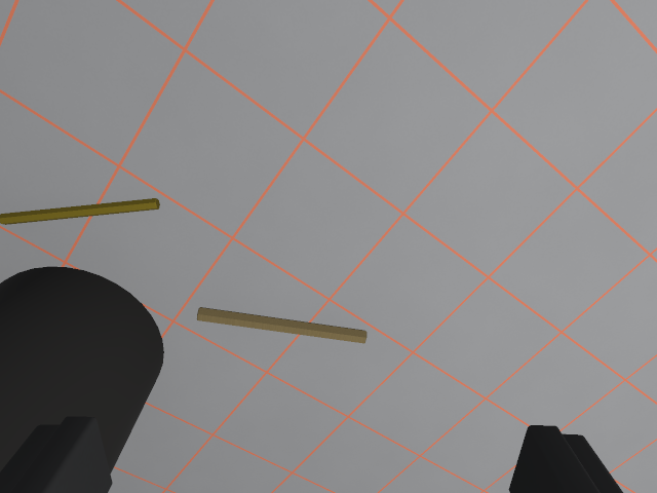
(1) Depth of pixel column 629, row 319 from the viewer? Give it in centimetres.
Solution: 18 cm
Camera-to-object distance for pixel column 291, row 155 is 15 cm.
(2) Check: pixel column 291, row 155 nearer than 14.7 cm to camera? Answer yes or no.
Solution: no
